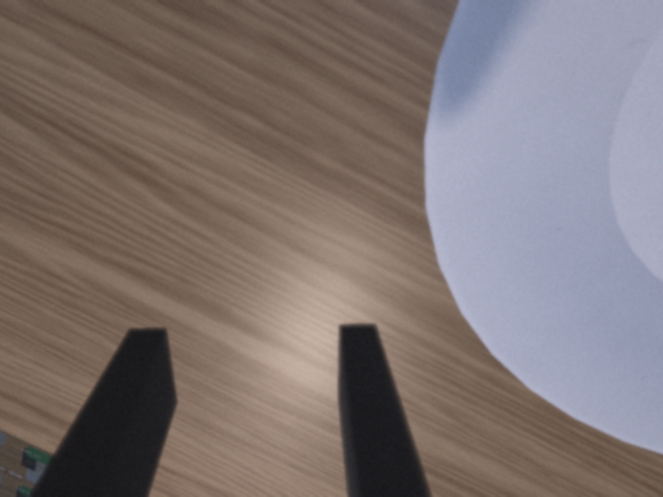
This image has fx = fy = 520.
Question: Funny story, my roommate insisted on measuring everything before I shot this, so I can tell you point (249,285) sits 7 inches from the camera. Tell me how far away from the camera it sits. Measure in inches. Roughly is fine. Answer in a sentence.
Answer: Point (249,285) sits 7 inches from the camera.

